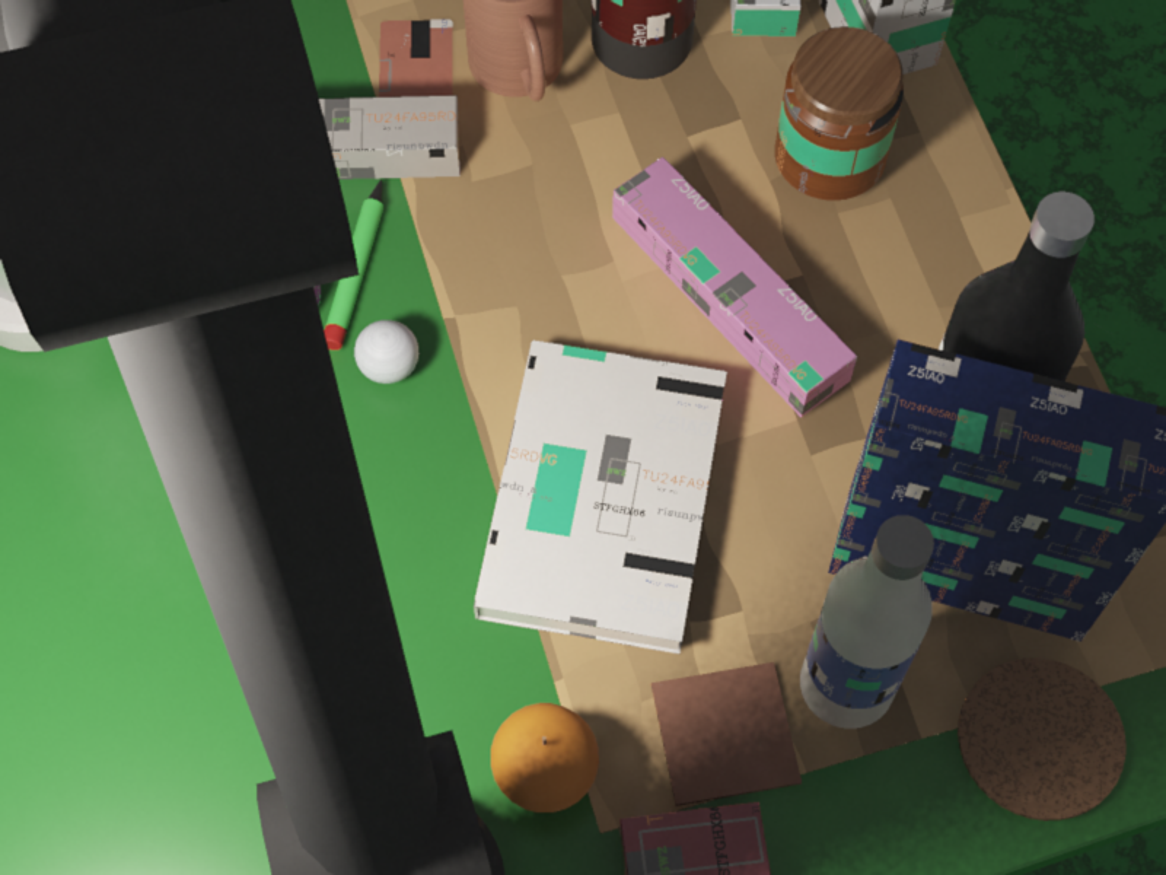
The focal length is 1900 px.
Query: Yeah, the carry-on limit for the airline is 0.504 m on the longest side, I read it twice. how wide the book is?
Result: 0.131 m.
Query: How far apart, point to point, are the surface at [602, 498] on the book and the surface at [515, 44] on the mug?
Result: 0.34 m.
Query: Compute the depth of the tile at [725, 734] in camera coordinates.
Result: 1.18 m.
